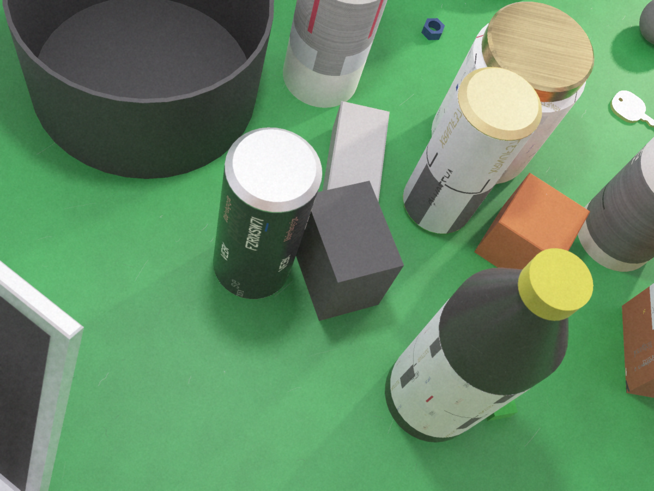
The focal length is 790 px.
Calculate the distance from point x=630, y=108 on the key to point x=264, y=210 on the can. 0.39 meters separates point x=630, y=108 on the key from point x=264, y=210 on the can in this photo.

0.39 meters, going by the figure you gave.

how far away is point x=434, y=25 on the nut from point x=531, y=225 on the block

I get 0.216 meters.

